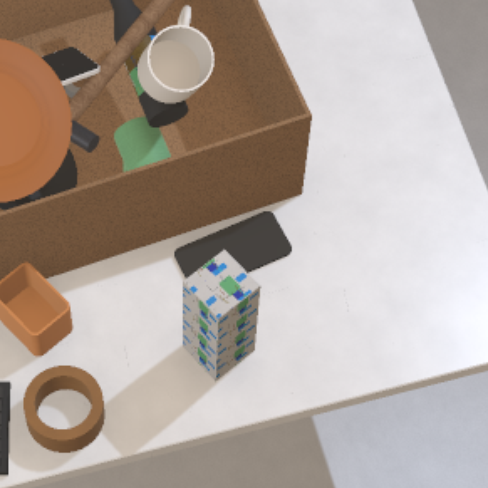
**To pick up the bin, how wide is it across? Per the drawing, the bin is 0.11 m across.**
0.11 m

